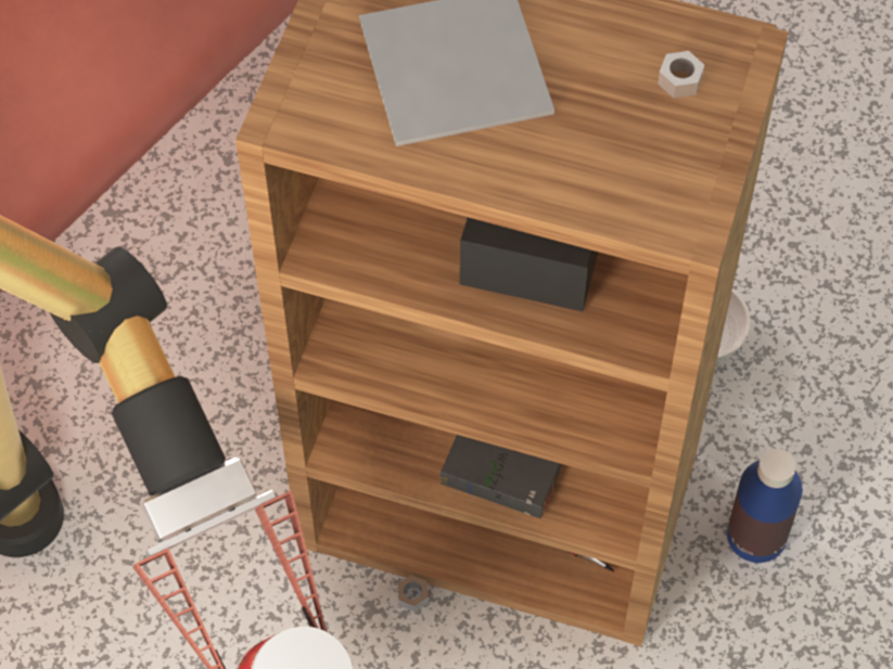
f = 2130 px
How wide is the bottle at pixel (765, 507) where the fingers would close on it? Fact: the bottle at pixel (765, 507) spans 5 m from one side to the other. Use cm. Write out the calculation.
5 m can't be right, so I'll go by the picture.
Distance: about 180.8 cm
Edge pixels: (736, 497), (795, 514)
Apparent size = sqrt((795 - 736)^2 + (514 - 497)^2) = 61 px
Real size = distance * apparent size / focal length = 180.8 * 61 / 2130 = 5.2 cm
